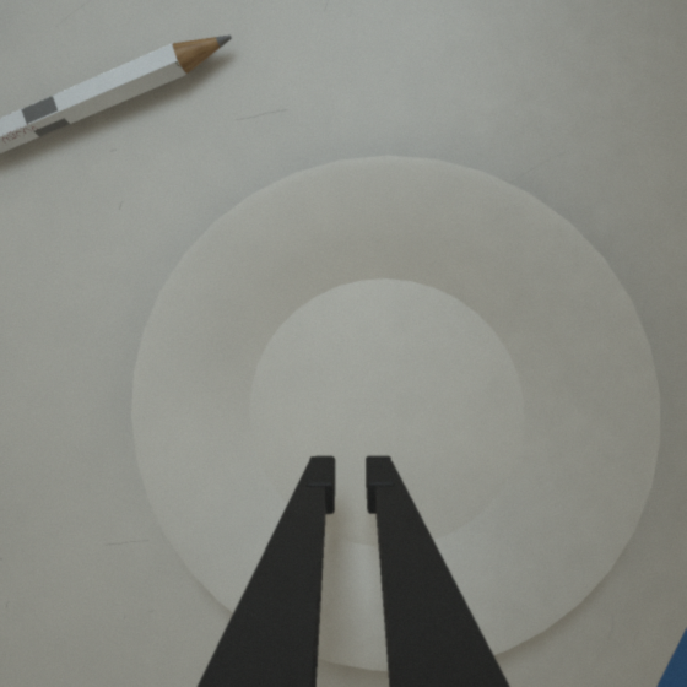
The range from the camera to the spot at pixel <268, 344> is 179 mm.
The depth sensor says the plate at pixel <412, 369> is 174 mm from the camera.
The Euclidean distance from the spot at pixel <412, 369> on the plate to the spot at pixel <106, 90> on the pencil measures 131 mm.
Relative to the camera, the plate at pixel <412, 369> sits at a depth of 174 mm.
